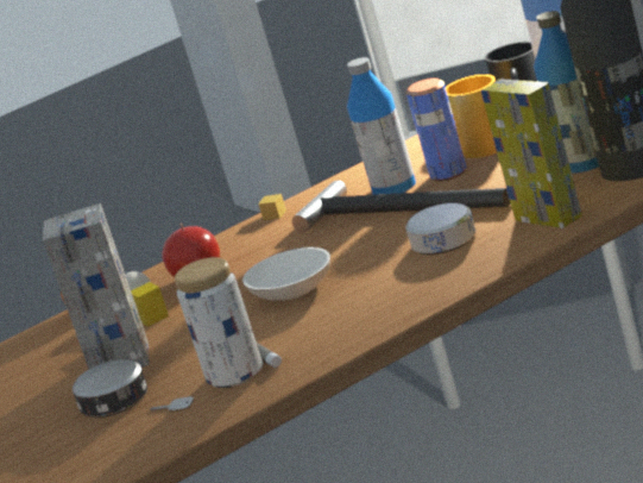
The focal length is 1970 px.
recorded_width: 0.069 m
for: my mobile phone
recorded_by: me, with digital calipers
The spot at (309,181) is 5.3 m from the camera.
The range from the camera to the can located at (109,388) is 2.3 m.
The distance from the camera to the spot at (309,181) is 5.3 m.
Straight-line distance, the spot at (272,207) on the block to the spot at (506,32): 1.5 m.
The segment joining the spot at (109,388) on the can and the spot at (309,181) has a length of 3 m.
